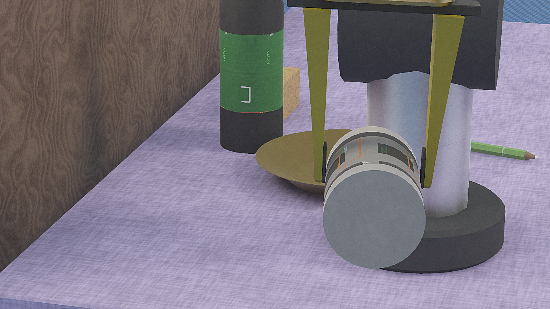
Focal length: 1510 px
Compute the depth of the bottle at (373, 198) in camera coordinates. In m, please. Looks like 0.816 m.
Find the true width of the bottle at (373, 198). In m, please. I'd say 0.053 m.
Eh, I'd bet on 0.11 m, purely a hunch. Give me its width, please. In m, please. That'd be about 0.053 m.
